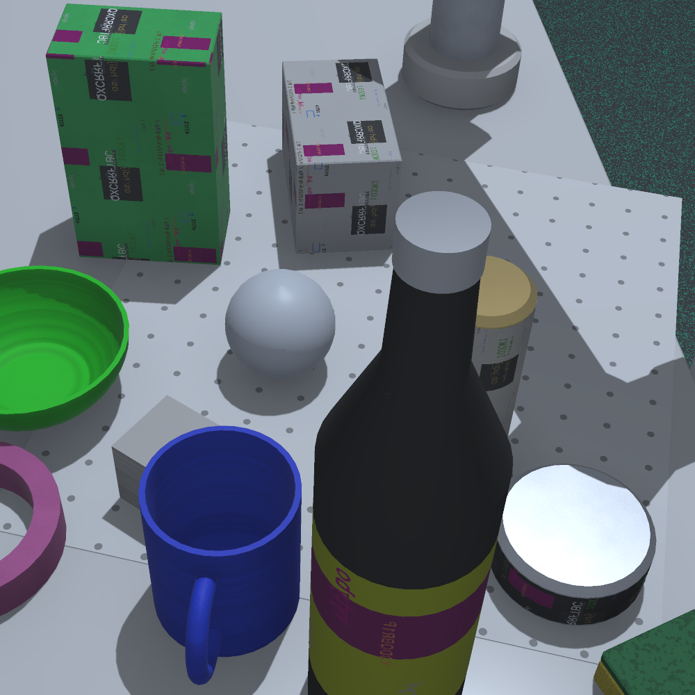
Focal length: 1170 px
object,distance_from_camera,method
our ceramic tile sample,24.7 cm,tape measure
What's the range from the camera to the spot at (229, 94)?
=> Approximately 93.2 cm
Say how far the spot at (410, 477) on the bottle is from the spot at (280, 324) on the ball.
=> Approximately 27.5 cm
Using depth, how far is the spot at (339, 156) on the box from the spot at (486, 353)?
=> Approximately 22.2 cm
